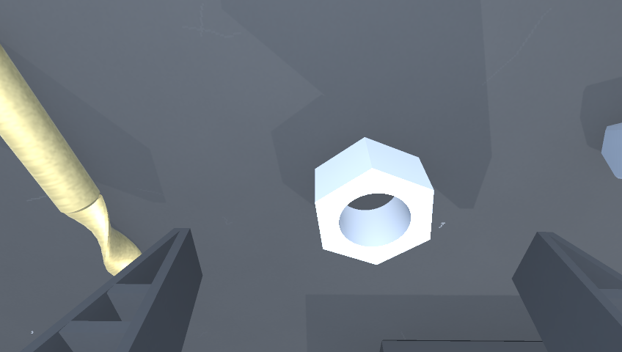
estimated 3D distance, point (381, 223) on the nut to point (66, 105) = 8 cm.
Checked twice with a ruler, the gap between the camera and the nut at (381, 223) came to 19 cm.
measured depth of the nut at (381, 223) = 19 cm.
